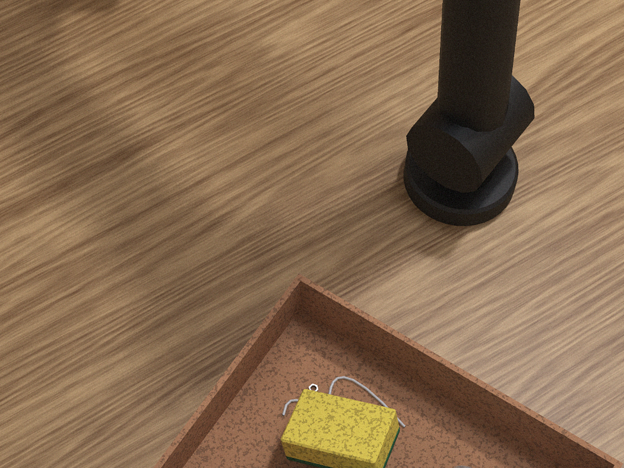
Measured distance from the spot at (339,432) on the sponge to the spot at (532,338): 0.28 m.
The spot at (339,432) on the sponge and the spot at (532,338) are 0.28 m apart.
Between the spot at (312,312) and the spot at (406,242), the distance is 0.15 m.
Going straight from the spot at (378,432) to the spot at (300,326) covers 0.2 m.
